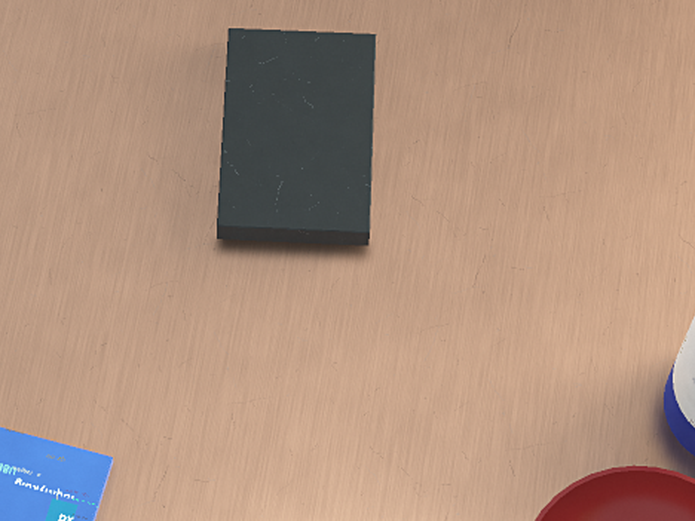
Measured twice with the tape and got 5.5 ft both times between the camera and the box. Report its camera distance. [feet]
5.5 ft
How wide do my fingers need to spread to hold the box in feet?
0.3 ft
